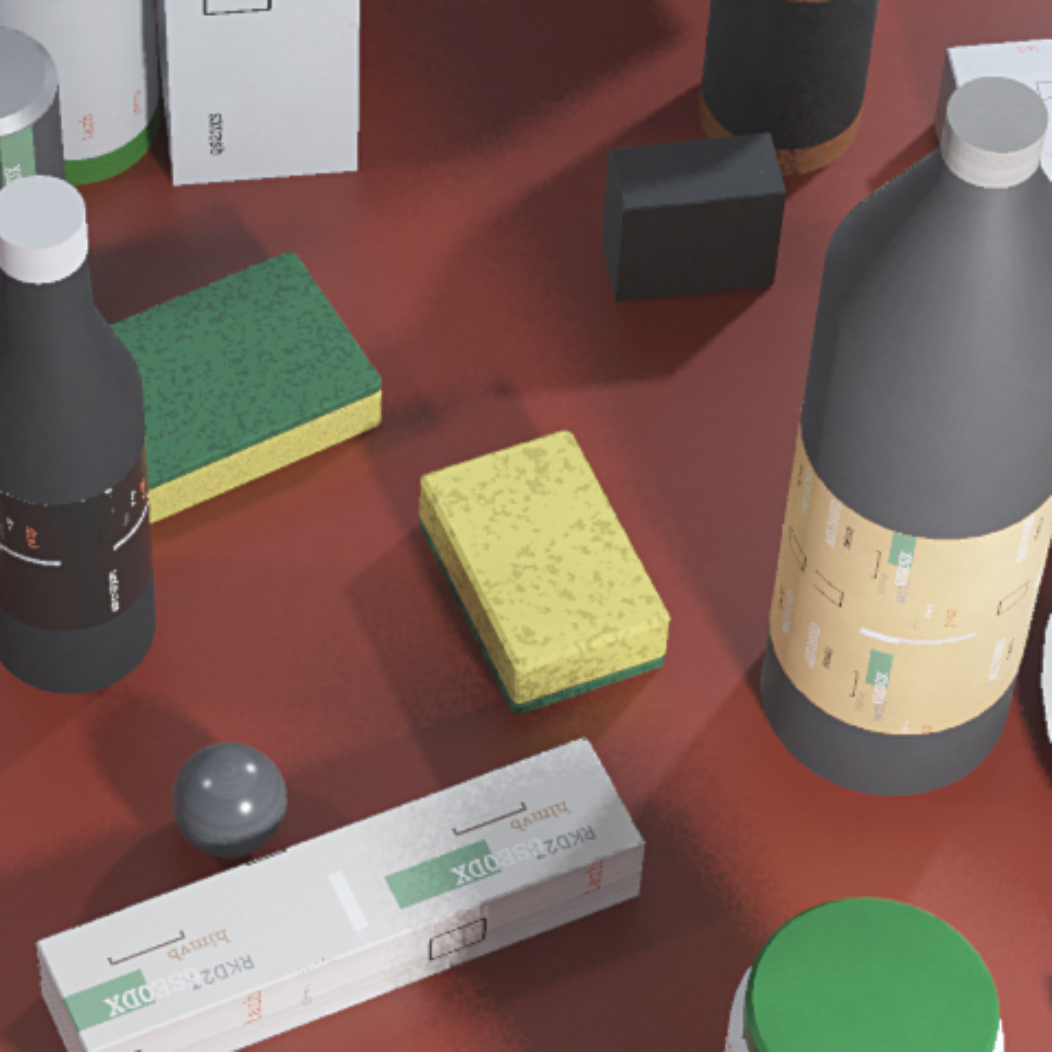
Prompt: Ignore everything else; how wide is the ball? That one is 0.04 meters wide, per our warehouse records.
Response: 0.04 meters

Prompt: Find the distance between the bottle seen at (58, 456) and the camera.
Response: around 1.47 meters

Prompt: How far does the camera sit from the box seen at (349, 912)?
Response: around 1.49 meters

